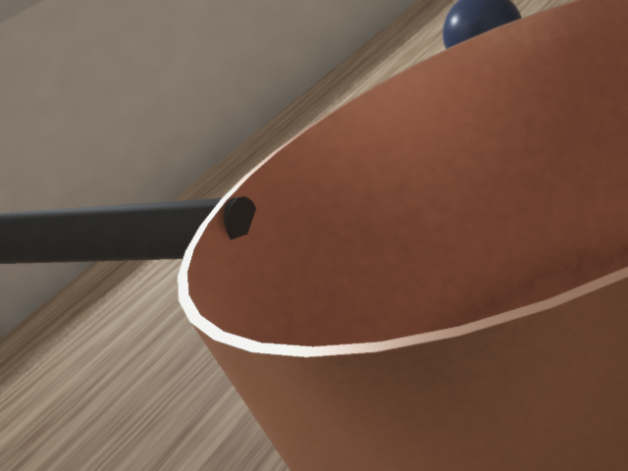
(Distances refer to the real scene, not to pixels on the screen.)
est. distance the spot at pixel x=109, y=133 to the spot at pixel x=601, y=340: 0.646 metres
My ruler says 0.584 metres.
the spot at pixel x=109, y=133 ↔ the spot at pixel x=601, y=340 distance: 0.584 metres
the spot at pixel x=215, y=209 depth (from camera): 0.256 metres
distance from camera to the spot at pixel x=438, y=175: 0.308 metres
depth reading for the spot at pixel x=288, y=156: 0.282 metres
